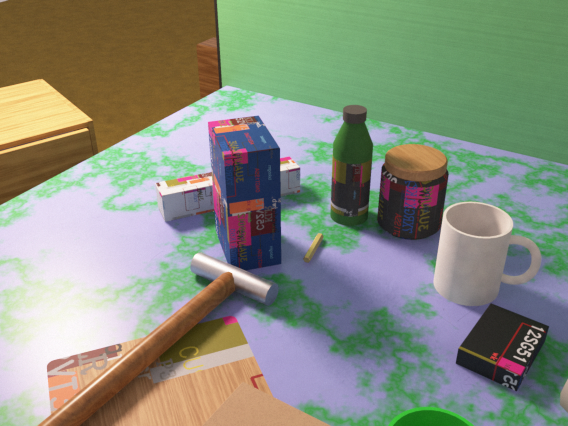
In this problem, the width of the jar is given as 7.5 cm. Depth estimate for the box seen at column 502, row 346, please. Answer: around 58.9 cm
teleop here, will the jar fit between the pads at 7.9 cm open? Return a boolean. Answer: true
